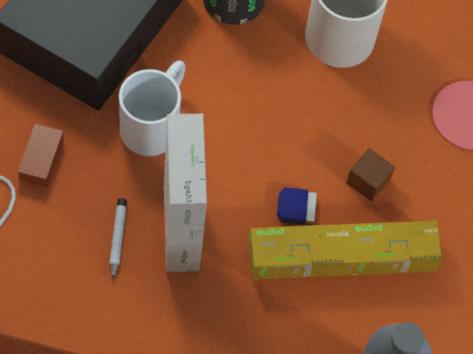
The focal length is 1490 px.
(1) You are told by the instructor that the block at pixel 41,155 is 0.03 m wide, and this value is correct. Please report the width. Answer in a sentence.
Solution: I'll go with the given 0.03 m.
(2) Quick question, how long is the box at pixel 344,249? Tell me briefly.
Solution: 0.17 m end to end.
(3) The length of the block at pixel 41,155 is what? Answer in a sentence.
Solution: It's 0.05 m long.
